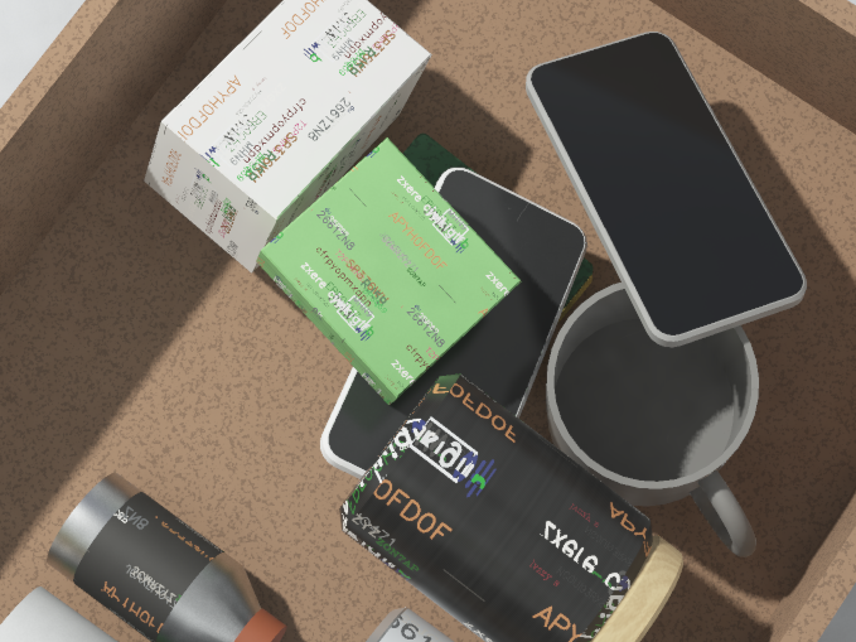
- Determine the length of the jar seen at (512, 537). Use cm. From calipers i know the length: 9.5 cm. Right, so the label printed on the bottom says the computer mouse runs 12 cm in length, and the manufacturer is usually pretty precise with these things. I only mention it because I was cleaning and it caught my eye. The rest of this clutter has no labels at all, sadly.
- 9.5 cm.
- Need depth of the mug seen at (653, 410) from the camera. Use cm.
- Roughly 73.2 cm.
